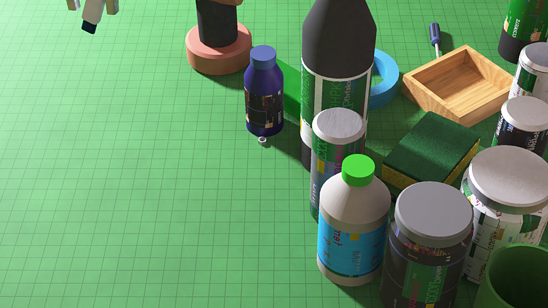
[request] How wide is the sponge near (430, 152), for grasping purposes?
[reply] 75 millimetres
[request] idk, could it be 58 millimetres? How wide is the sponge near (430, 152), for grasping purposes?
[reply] 75 millimetres
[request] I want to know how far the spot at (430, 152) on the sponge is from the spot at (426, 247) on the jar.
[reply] 228 millimetres
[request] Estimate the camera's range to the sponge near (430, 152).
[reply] 863 millimetres
